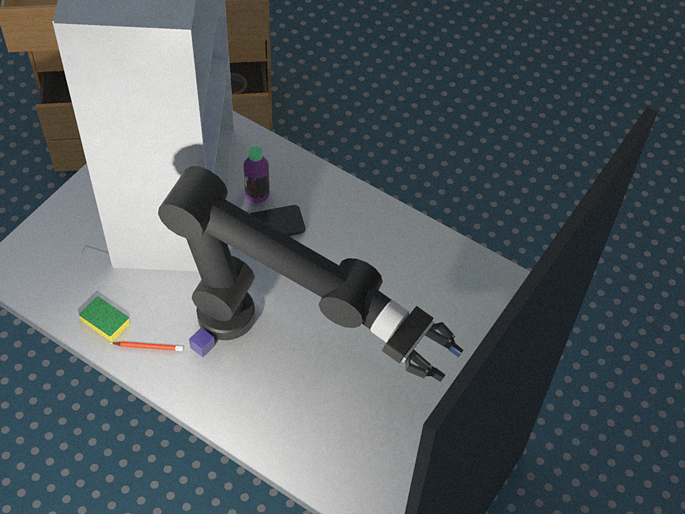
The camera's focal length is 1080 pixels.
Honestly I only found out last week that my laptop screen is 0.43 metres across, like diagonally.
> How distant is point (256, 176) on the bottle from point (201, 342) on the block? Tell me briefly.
About 0.4 metres, straight-line.
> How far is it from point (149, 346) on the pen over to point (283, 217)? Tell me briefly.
About 0.42 metres, straight-line.
